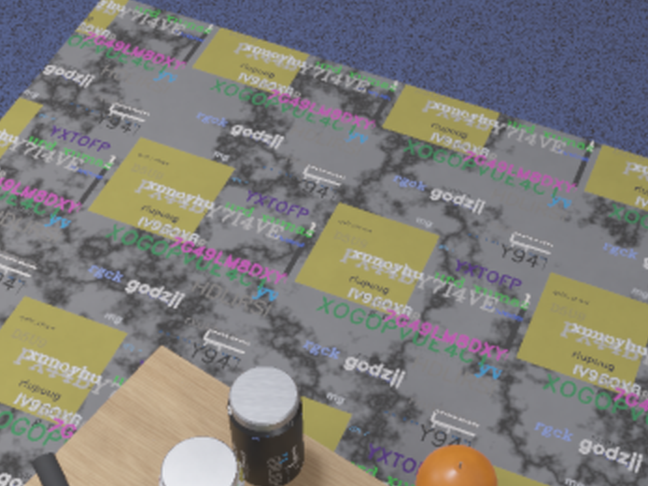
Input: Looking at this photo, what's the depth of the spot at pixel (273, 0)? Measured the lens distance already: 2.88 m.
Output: 2.88 m
